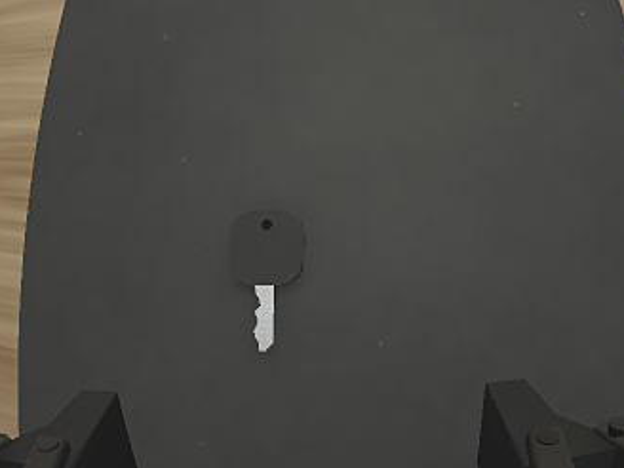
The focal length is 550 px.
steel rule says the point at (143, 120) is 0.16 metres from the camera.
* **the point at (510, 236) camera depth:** 0.14 metres
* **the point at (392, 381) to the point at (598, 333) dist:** 0.06 metres
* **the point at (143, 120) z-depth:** 0.16 metres
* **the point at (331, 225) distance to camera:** 0.14 metres
